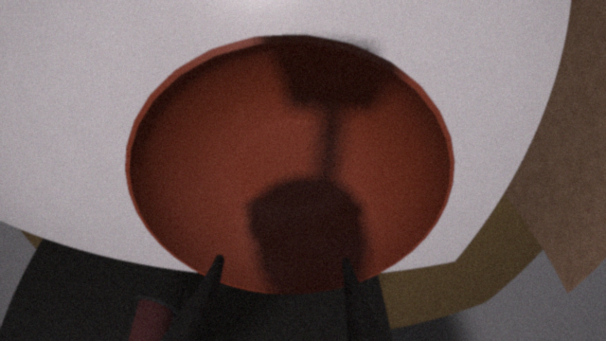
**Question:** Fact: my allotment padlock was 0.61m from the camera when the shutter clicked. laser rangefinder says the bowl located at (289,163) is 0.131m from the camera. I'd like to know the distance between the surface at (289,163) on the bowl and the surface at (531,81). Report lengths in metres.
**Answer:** 0.171m

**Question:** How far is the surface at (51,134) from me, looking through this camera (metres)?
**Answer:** 0.109m

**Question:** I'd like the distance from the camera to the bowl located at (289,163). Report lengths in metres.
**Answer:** 0.131m

